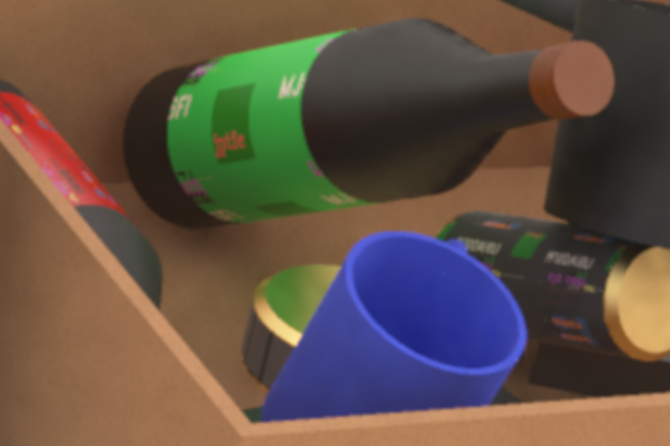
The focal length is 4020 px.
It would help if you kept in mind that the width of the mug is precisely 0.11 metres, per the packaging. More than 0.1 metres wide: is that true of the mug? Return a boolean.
True
